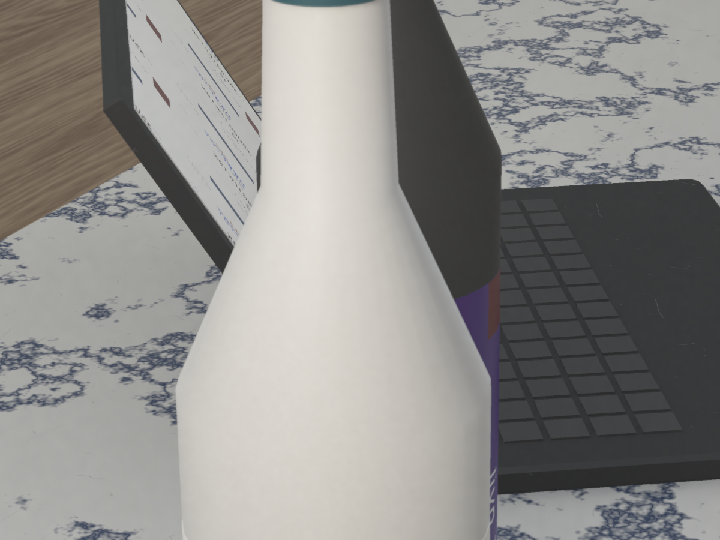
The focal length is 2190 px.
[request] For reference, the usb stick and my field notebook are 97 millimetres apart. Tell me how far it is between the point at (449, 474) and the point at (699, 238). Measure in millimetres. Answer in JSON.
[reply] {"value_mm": 587}
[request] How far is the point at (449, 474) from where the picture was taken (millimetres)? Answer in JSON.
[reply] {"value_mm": 508}
